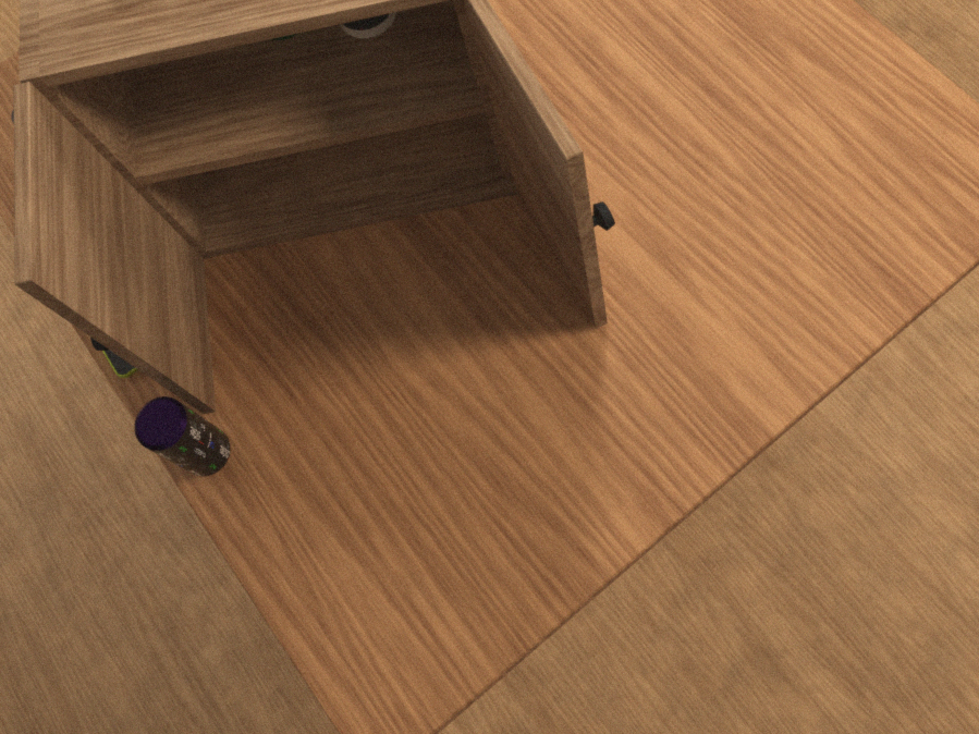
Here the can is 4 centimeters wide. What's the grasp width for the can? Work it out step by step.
Physical span = 4.0 cm (given)
Answer: 4.0 cm
